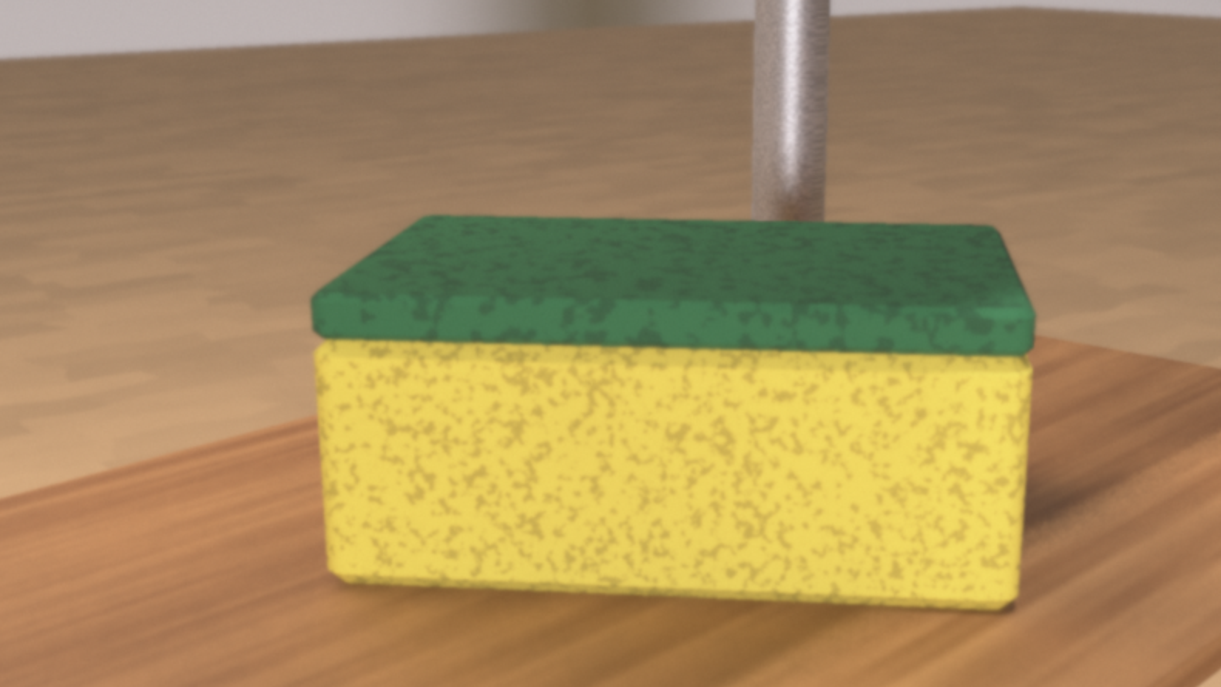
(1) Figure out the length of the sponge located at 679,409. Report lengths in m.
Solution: approx. 0.088 meters
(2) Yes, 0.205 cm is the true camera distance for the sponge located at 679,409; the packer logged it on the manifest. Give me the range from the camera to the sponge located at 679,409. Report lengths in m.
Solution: I think there's been a mix-up: it looks like 0.205 meters, not 0.205 cm.
